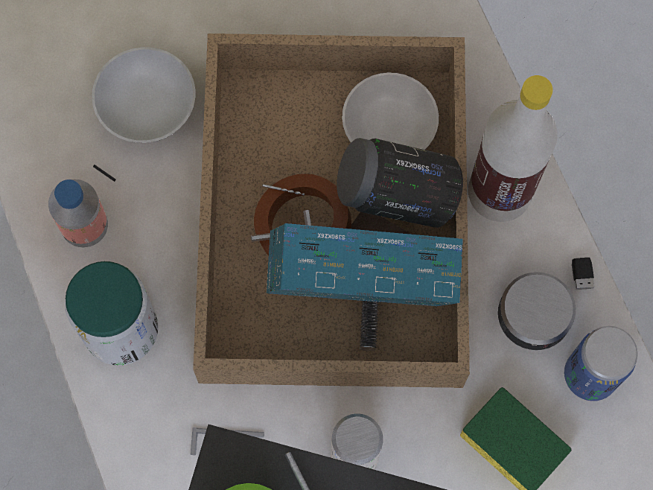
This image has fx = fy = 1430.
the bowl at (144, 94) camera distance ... 1.72 m
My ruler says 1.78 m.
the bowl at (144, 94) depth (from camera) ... 1.78 m
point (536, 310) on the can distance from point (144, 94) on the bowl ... 0.55 m
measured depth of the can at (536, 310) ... 1.67 m
